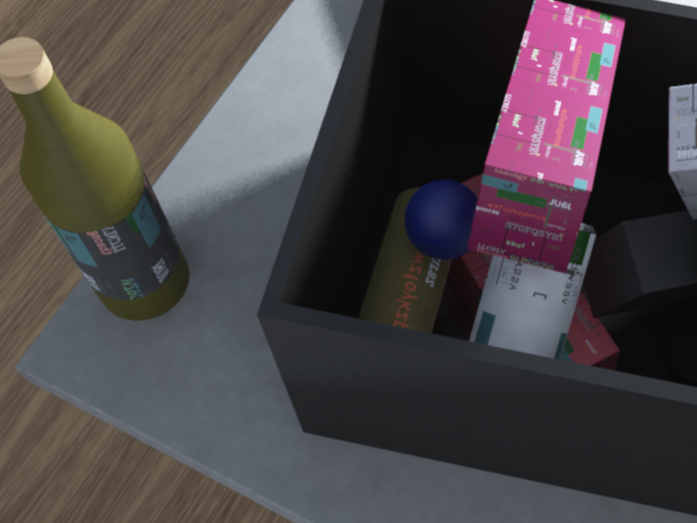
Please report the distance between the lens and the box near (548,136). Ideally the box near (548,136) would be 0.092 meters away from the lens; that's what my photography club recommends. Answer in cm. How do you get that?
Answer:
Real span ≈ 6.6 cm
Endpoints: (498, 121), (599, 147)
Span in pixels = √((599 − 498)² + (147 − 121)²) = 104 px
Focal length ≈ 1160 px
Distance from the camera = focal length × real span ÷ span in pixels = 1160 × 6.6 ÷ 104 = 73.6 cm
